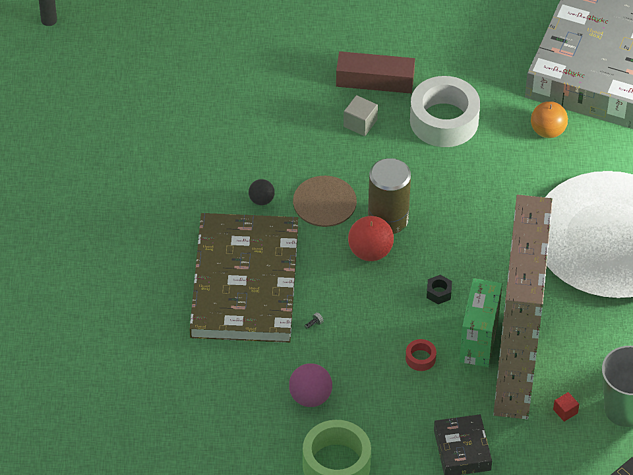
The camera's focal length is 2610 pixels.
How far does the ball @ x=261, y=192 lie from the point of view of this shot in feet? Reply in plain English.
Depth: 13.8 feet.
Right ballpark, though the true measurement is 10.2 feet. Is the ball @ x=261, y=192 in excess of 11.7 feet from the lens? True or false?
False.
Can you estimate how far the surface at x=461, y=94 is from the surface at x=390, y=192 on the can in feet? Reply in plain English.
0.7 feet
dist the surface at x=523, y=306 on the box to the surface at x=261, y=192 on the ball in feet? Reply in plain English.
It comes to 1.5 feet.
